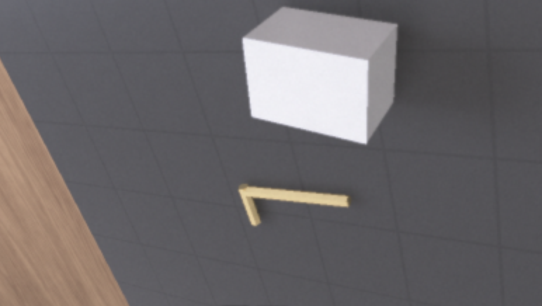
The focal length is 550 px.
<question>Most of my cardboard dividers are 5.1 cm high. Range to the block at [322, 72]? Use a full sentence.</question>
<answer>The z-distance from the camera to the block at [322, 72] is 15.8 cm.</answer>
